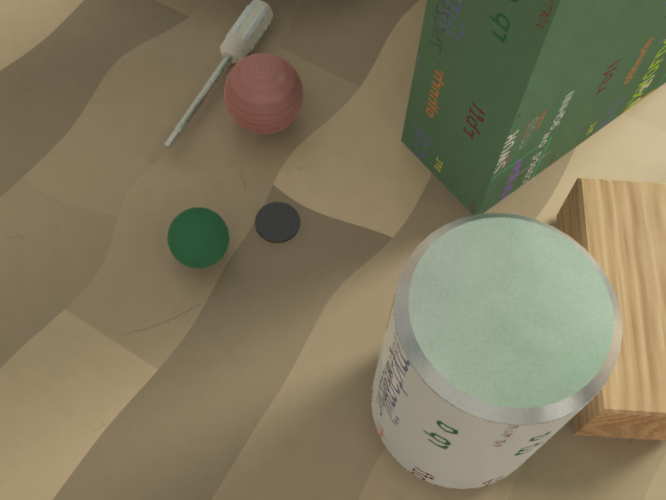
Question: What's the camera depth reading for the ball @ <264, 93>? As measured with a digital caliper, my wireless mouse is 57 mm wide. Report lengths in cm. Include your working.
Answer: Real size ≈ 3.8 cm
Edge pixels: (224, 93), (303, 93)
Apparent size = 303 − 224 = 79 px
Focal length ≈ 820 px
Depth = focal length × real size / apparent size = 820 × 3.8 / 79 = 39.4 cm
